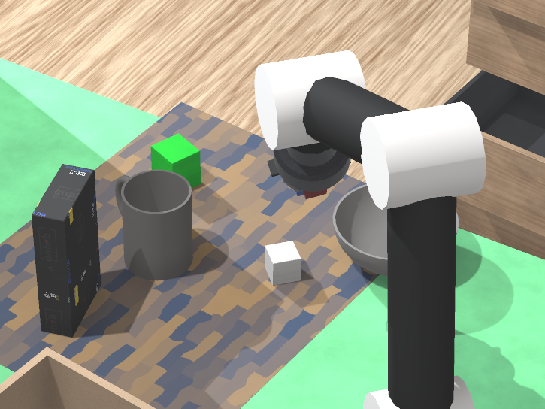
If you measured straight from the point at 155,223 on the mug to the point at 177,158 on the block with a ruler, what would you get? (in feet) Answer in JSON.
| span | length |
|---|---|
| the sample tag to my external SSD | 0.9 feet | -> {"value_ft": 0.5}
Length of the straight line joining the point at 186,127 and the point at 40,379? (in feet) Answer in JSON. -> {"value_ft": 1.9}
